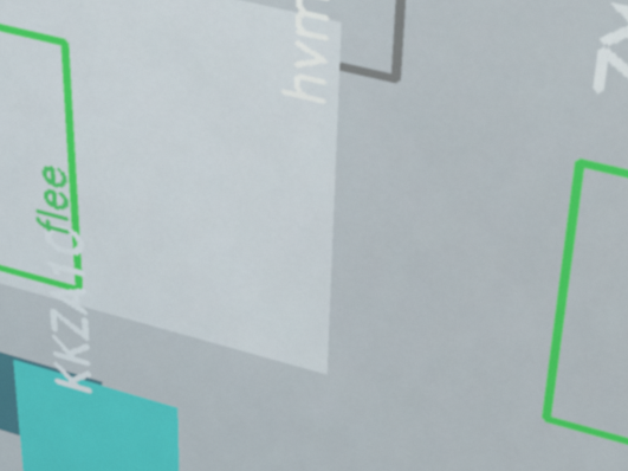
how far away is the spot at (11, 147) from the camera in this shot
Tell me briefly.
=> 0.31 metres.
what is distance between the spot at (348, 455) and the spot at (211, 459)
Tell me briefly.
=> Around 0.025 metres, point to point.
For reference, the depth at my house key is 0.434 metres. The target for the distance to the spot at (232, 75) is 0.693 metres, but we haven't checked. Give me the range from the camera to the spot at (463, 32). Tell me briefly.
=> Roughly 0.269 metres.
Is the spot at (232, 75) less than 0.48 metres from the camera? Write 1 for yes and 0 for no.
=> 1
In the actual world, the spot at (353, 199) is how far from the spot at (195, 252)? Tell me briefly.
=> Just about 0.03 metres.
